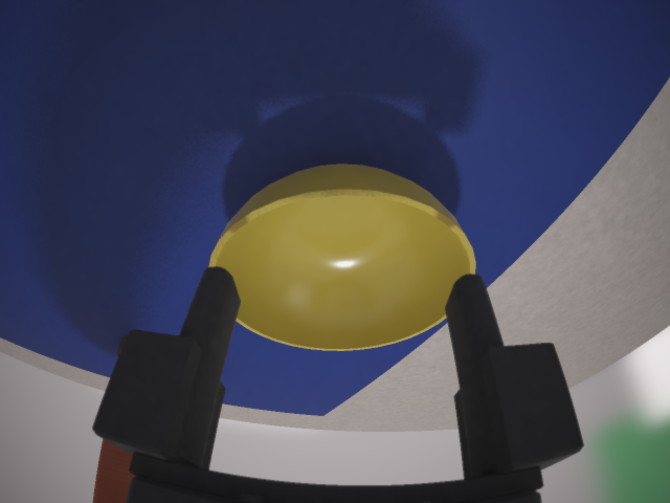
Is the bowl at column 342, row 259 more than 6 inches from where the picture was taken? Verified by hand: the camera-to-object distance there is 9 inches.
Yep
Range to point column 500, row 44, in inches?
4.8 inches
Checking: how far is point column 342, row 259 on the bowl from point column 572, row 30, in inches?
7.8 inches
